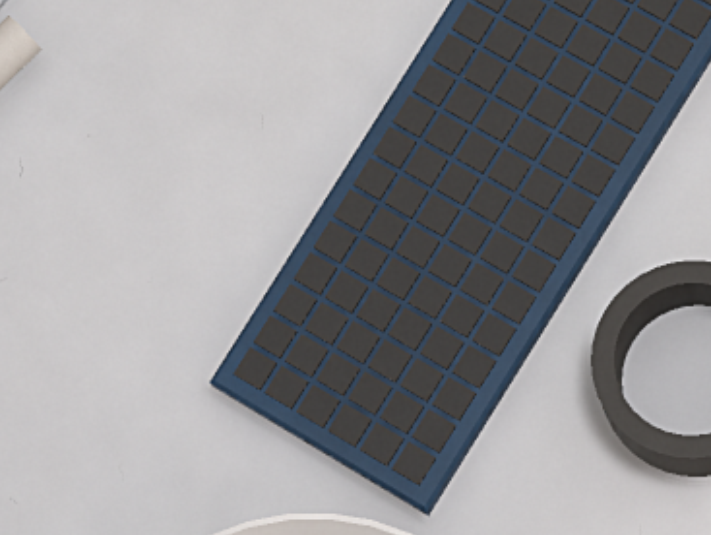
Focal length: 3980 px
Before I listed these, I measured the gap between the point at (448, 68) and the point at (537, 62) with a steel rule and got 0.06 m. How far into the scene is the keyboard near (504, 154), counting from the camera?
2.64 m

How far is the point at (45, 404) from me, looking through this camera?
2.67 m

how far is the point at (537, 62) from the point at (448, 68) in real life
0.06 m

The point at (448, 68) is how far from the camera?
2.66 m

